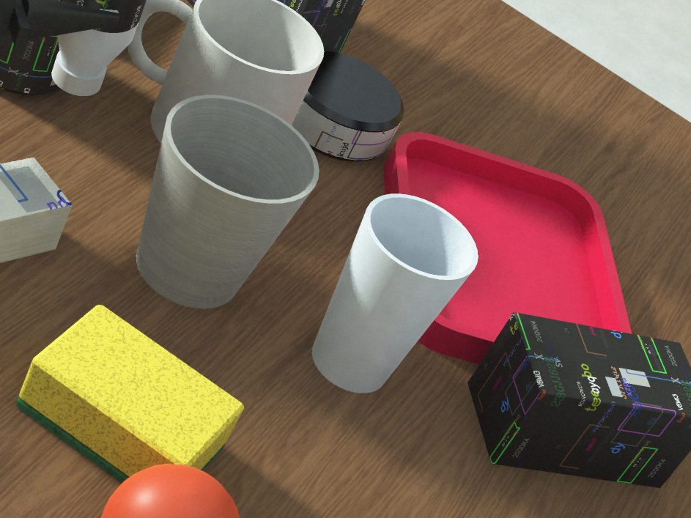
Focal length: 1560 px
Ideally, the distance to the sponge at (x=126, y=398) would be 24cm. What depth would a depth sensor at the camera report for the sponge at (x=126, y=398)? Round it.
77cm
